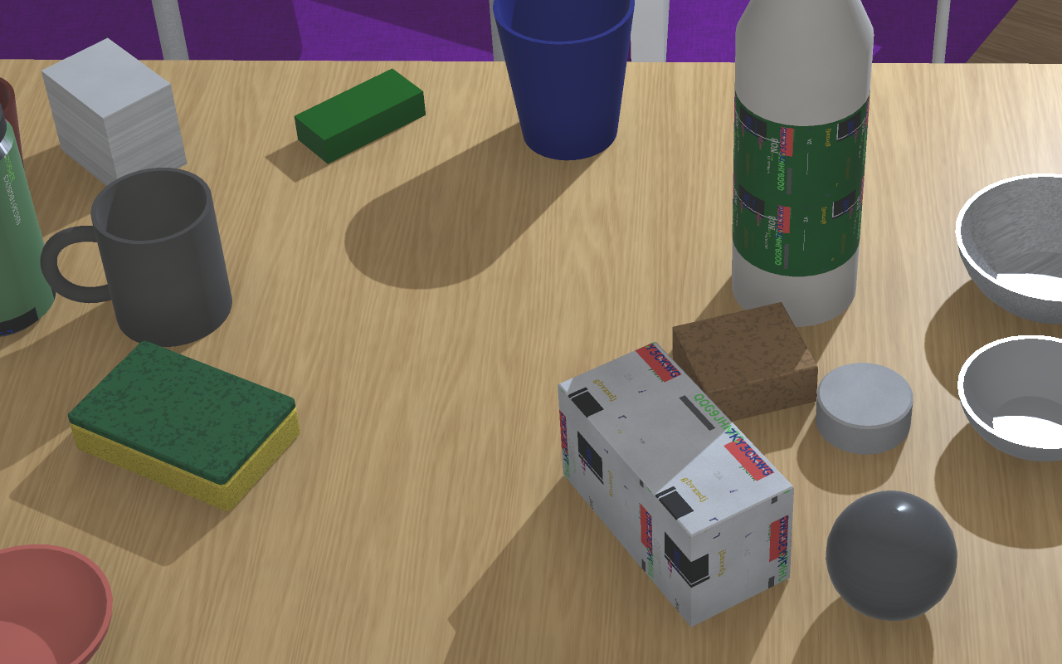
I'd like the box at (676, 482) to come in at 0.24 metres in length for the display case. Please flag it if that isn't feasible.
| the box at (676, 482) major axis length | 0.15 metres. |
